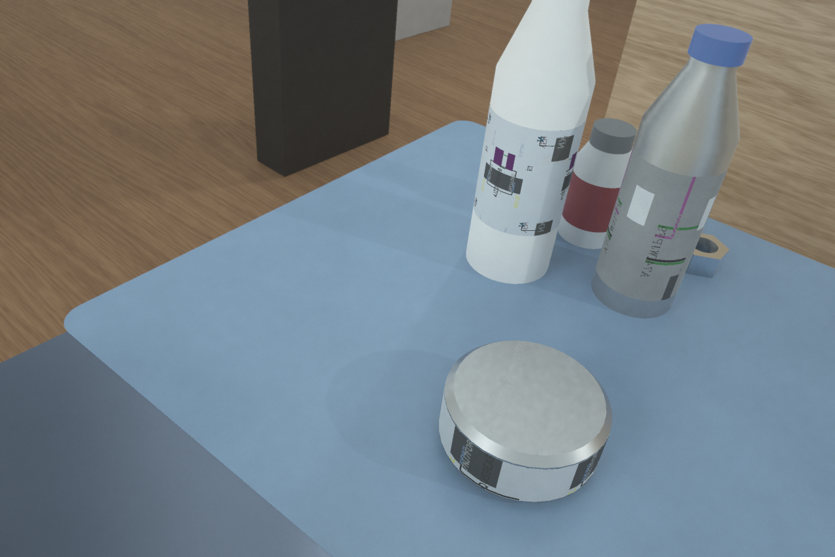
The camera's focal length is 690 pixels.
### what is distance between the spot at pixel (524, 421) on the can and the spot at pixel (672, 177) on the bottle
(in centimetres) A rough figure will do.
Approximately 17 cm.

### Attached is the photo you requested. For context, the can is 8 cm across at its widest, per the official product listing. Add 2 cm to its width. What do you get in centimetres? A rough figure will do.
That comes to 10 cm.

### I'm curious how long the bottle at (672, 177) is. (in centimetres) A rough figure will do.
18 cm end to end.

